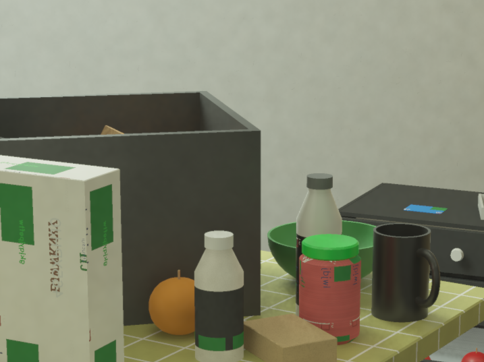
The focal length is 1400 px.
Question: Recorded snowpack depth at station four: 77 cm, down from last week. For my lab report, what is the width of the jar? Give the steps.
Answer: Depth: about 154.1 cm
Opposite edges: (299, 289), (360, 289)
Apparent size = 360 - 299 = 61 px
True size = depth * apparent size / focal length = 154.1 * 61 / 1400 = 6.7 cm
